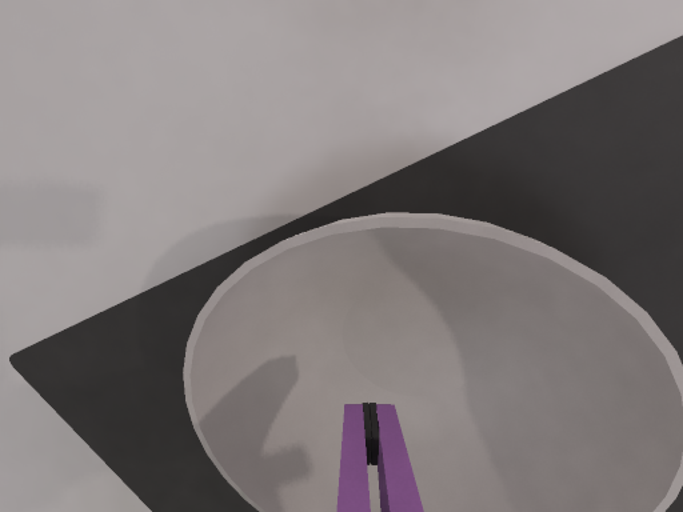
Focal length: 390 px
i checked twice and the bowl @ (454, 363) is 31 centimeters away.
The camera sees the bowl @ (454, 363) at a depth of 31 centimeters.
